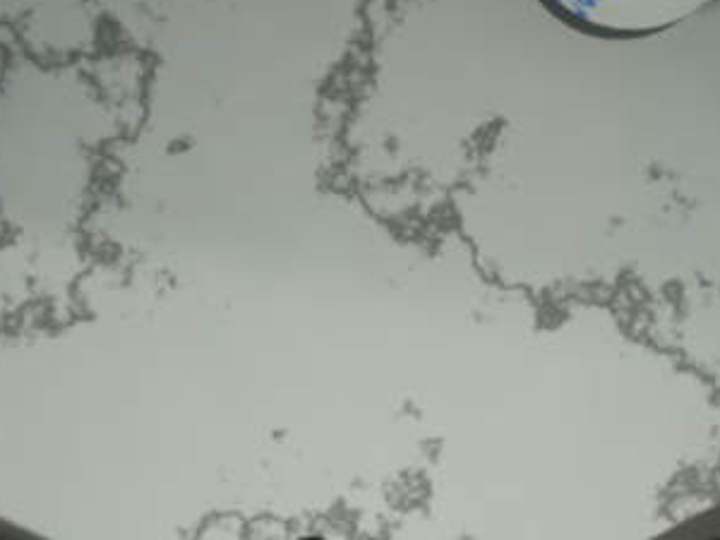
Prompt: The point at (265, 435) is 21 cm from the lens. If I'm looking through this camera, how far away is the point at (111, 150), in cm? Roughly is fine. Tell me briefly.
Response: Depth: 21 cm.

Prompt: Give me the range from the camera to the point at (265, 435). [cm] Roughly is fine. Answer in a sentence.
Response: I'll go with the given 21 cm.

